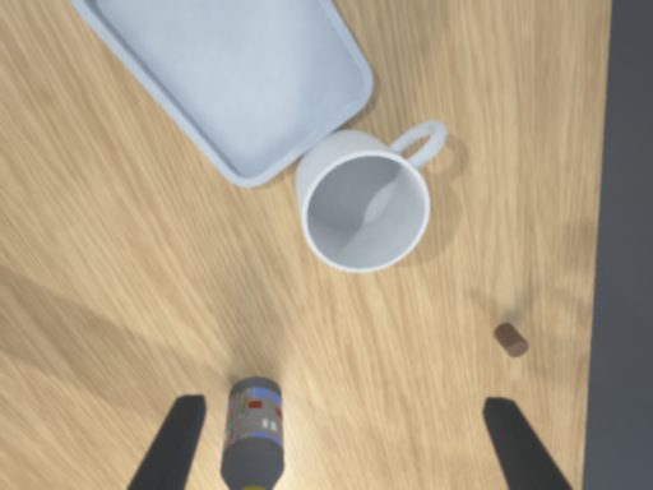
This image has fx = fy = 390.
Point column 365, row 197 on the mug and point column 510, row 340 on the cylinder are 221 mm apart.
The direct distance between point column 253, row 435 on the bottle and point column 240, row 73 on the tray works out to 299 mm.
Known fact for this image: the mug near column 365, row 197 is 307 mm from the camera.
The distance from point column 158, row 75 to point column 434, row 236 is 243 mm.
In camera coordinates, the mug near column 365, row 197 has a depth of 307 mm.
